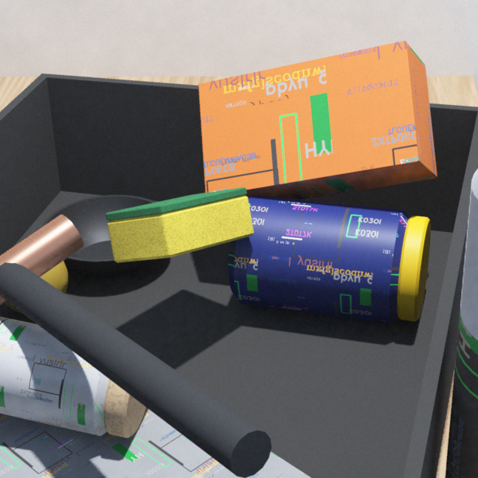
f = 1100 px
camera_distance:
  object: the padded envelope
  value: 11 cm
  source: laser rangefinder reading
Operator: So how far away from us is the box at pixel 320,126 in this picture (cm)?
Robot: The camera is 83.4 cm from the box at pixel 320,126.
